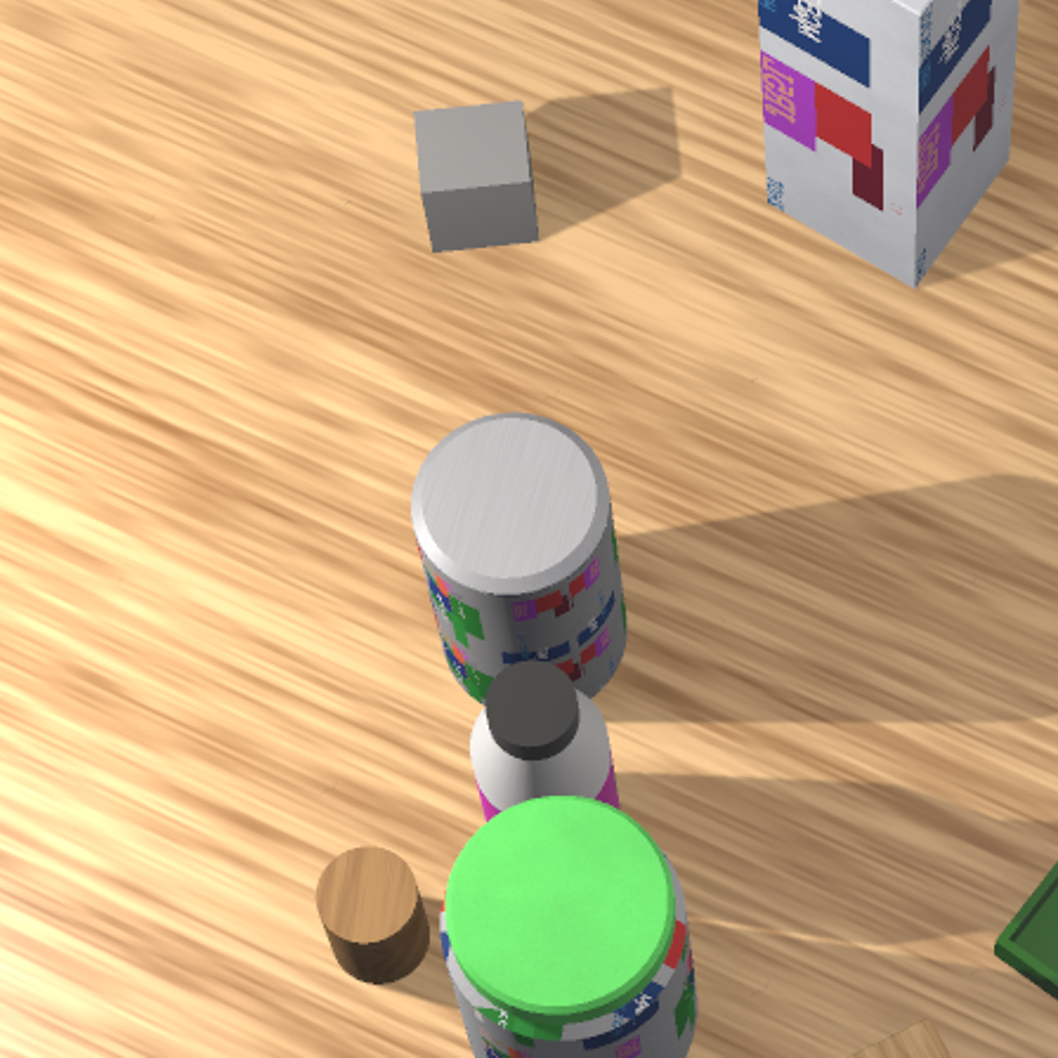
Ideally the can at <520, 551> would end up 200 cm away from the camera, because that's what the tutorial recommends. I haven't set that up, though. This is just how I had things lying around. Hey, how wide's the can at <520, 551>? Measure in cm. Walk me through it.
Depth ≈ 141.3 cm
Edges: (426, 572), (615, 546)
Size in the image = √((615 - 426)² + (572 - 546)²) = 191 px
Focal length ≈ 4270 px
Actual size = depth × size in the image / focal length = 141.3 × 191 / 4270 = 6.3 cm
